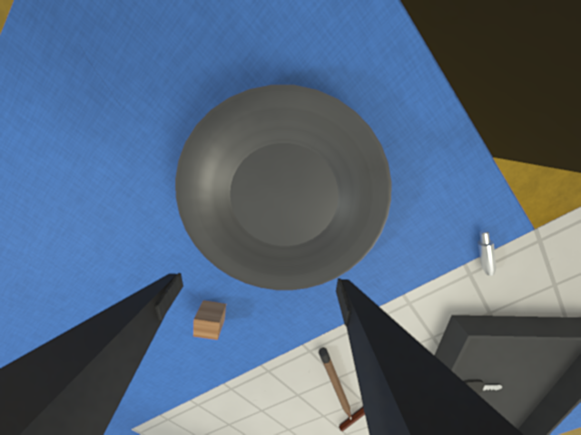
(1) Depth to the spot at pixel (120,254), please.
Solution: 18.9 centimeters
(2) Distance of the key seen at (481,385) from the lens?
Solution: 24.9 centimeters
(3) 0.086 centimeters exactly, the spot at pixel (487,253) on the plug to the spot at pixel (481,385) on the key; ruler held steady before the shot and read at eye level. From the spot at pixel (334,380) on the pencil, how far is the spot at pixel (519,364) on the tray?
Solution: 20.2 centimeters
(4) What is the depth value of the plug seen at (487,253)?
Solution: 17.5 centimeters
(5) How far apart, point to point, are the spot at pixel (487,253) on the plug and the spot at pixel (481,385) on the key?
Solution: Roughly 18.9 centimeters. The 0.086 centimeters figure must have the wrong number or unit.
